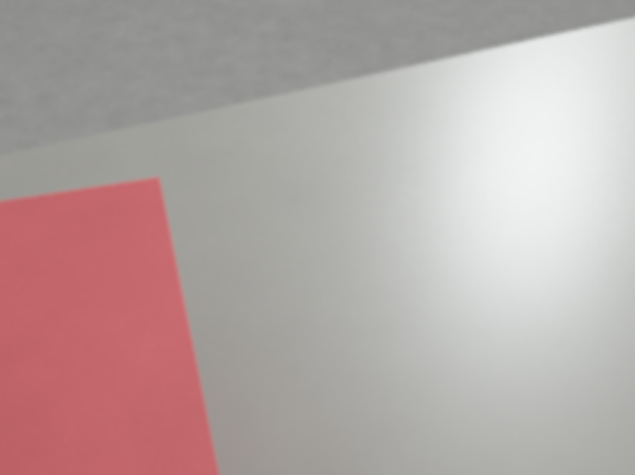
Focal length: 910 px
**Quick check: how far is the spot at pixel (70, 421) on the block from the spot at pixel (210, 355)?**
Around 12.5 cm, point to point.

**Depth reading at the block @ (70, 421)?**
Roughly 21.4 cm.

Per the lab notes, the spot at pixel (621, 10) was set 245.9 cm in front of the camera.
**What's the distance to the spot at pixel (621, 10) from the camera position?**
That's given as 245.9 cm.

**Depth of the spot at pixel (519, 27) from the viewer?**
Depth: 238.4 cm.

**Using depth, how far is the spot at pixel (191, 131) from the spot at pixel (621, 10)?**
Straight line: 228.3 cm.

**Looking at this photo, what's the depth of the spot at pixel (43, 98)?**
The depth is 212.1 cm.

